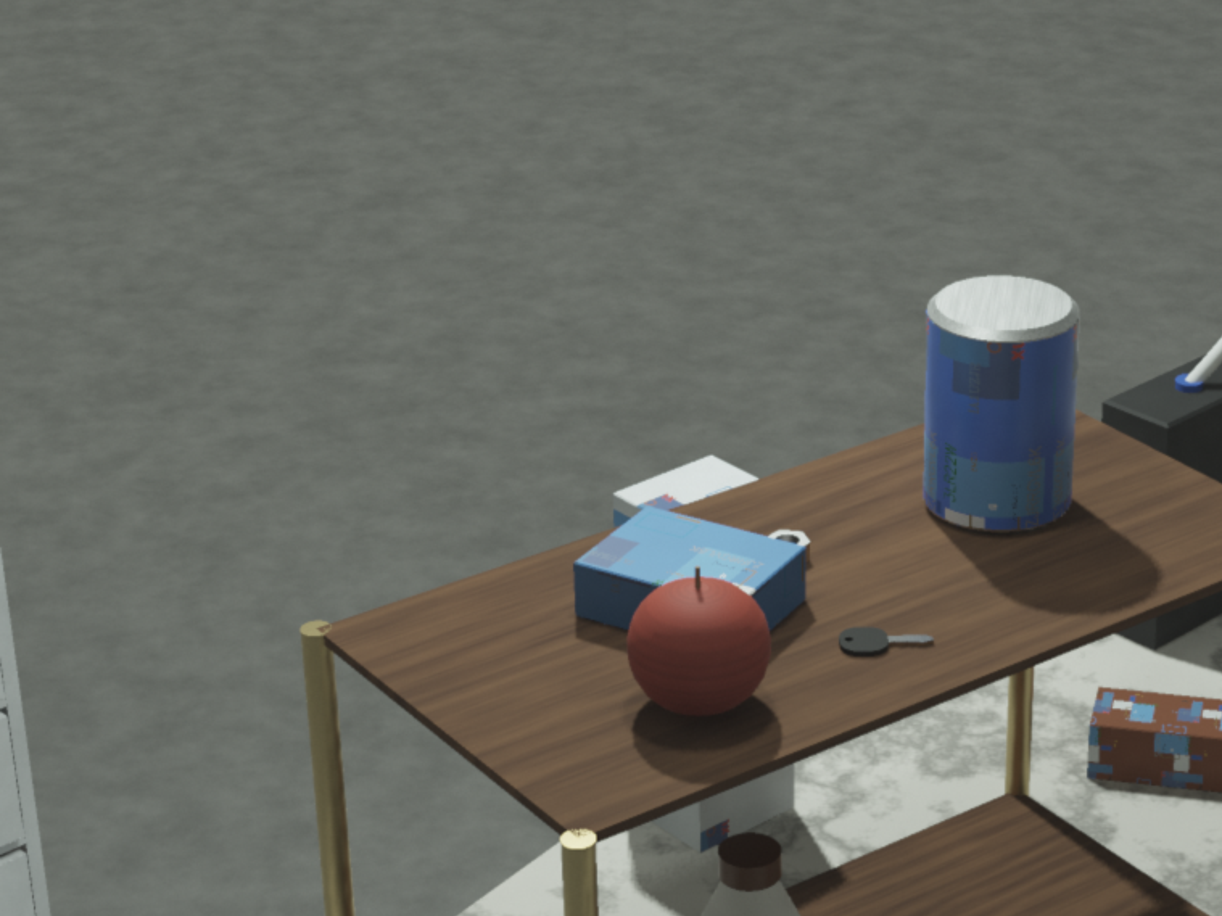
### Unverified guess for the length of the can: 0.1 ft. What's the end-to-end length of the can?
0.4 ft.

